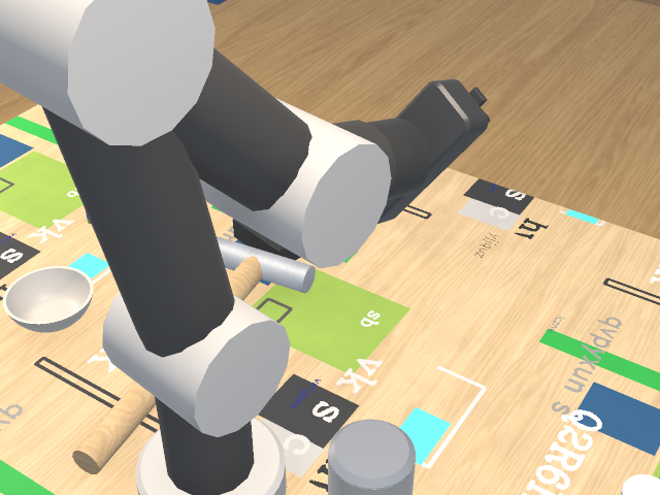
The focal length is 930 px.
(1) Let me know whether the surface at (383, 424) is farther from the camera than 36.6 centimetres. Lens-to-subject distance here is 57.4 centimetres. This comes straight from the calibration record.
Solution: Yes
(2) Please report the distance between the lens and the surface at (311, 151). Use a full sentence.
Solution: Along the camera's viewing axis, the surface at (311, 151) is 54.4 centimetres out.
